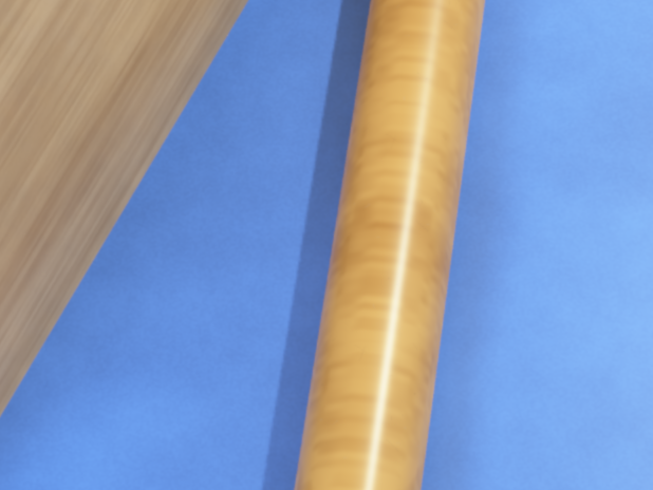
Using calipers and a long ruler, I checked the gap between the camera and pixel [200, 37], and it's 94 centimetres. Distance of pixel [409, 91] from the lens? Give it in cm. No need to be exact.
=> 91 centimetres
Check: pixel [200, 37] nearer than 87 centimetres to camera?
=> no
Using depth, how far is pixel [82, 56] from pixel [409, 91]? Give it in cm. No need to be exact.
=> 10 centimetres
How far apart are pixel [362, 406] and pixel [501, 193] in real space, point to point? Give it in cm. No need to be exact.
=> 10 centimetres
